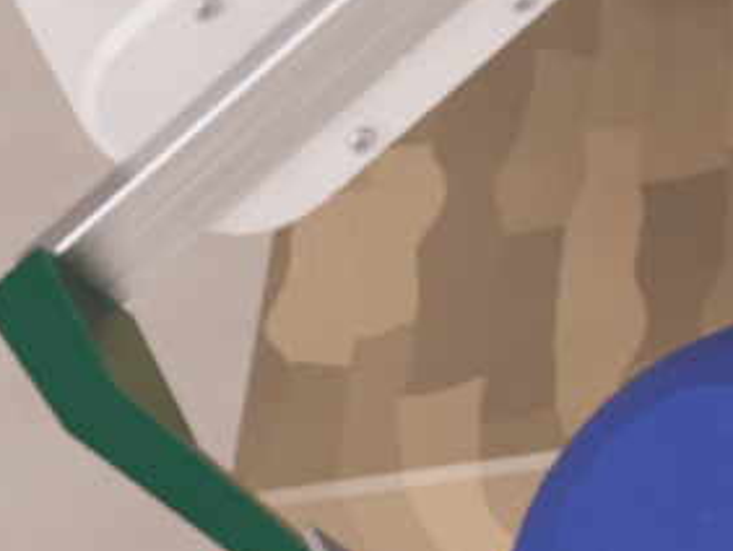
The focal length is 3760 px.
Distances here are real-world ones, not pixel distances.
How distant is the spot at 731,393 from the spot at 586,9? 302 millimetres
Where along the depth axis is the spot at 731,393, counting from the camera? 484 millimetres
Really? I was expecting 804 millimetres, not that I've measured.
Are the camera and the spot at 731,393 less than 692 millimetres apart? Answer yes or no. Yes
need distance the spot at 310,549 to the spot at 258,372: 212 millimetres
